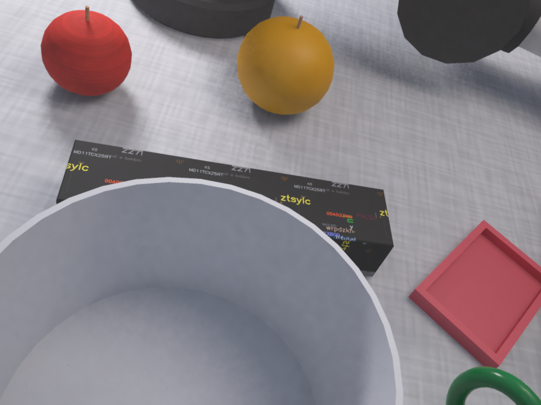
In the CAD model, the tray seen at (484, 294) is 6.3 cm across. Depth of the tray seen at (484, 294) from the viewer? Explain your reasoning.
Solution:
Physical size = 6.3 cm, as given
Edge pixels: (444, 259), (525, 327)
Size in pixels = √((525 - 444)² + (327 - 259)²) = 106 px
Focal length ≈ 550 px
Depth = focal length · physical size / size in pixels = 550 · 6.3 / 106 = 32.7 cm
